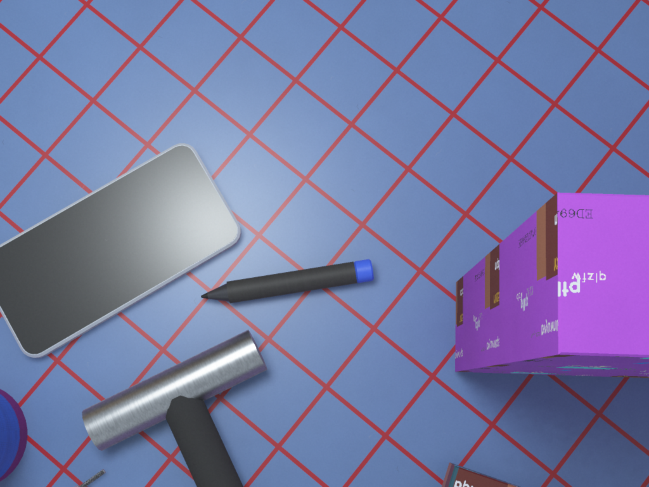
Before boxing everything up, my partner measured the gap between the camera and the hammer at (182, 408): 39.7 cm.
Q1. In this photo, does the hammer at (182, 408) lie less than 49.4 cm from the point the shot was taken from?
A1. yes

